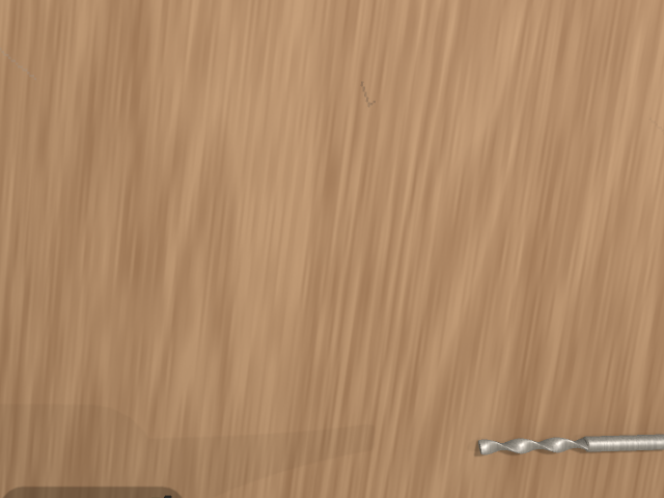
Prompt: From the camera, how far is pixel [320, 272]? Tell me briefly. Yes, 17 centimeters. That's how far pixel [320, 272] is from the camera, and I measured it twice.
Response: It's 17 centimeters away.

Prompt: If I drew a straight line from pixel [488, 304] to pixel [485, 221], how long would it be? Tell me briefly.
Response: I get 2.8 centimeters.

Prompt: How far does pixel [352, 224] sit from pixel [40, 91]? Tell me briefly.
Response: 10.9 centimeters

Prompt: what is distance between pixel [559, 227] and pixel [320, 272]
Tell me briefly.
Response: Straight line: 8.1 centimeters.

